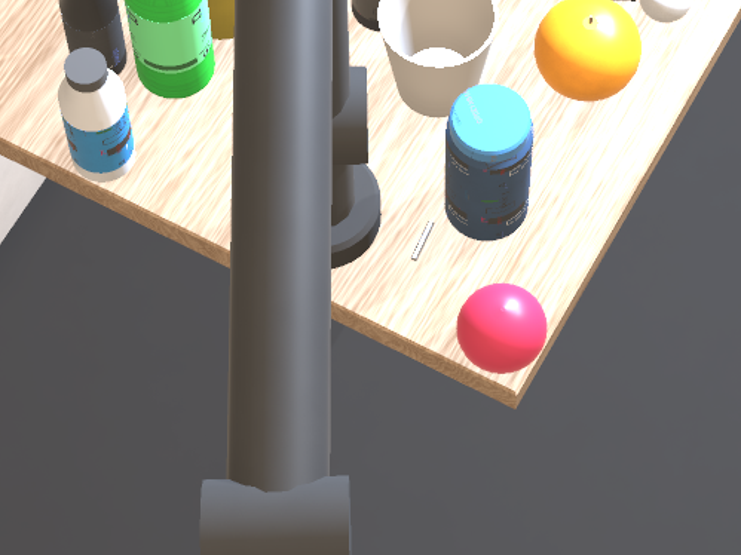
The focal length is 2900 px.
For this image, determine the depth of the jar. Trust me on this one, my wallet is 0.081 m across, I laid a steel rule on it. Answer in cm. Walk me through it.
Real size ≈ 6.1 cm
Endpoints: (446, 161), (531, 163)
Size in the image = √((531 - 446)² + (163 - 161)²) = 85 px
Distance = focal length × real size / size in the image = 2900 × 6.1 / 85 = 208.1 cm
